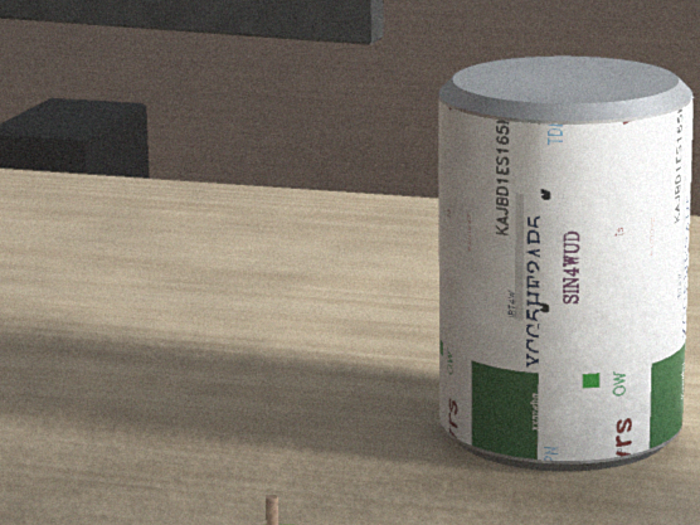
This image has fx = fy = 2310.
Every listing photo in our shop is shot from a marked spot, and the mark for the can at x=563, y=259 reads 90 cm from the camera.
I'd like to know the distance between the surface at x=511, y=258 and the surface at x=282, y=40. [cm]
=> 524.6
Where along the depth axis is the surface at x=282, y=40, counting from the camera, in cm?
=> 611.4
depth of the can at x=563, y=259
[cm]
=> 90
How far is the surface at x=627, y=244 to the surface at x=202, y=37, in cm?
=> 533.3
